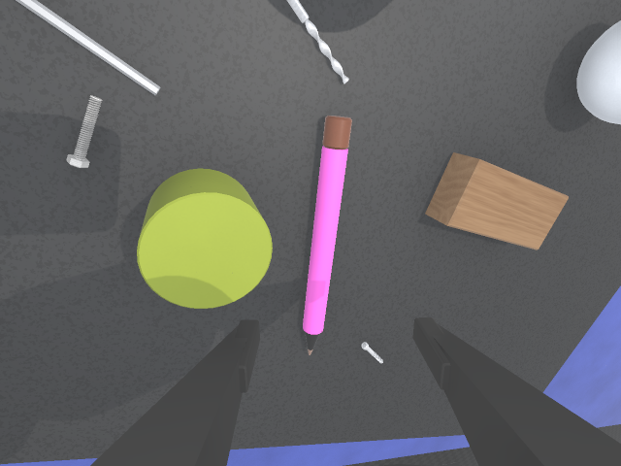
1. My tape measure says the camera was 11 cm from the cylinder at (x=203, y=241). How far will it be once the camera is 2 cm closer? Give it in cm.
9 cm
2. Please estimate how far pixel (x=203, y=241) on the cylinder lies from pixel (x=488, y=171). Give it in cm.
roughly 13.6 cm
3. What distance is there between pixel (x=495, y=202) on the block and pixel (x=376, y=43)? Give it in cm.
roughly 9.8 cm
